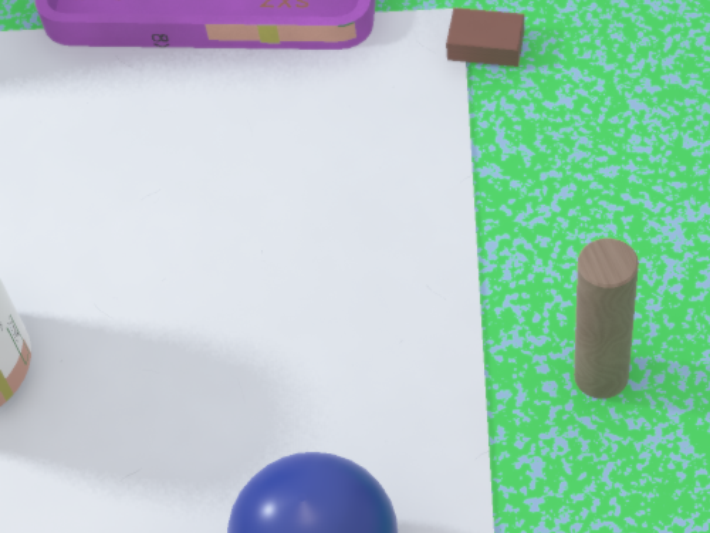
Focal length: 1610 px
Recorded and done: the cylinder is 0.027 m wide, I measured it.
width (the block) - 0.044 m
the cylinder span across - 0.027 m
